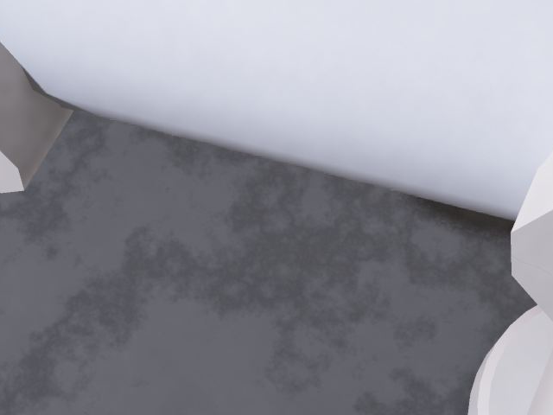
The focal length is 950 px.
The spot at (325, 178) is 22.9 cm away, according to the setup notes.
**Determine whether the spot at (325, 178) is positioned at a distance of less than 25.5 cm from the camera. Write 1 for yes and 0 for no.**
1

